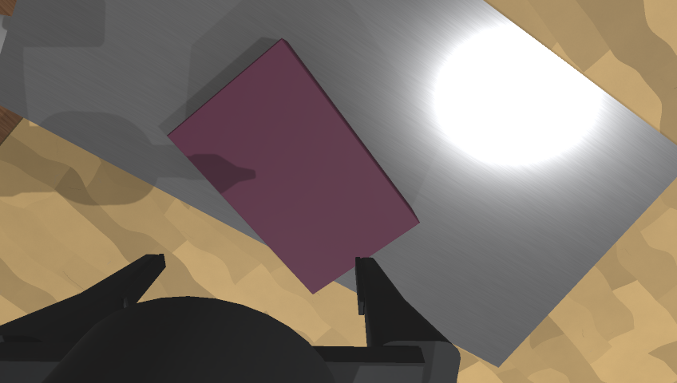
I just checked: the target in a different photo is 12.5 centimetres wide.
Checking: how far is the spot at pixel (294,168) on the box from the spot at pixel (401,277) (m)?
0.141

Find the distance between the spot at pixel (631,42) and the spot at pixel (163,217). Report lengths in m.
0.38

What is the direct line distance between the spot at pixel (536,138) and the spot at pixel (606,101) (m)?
0.056

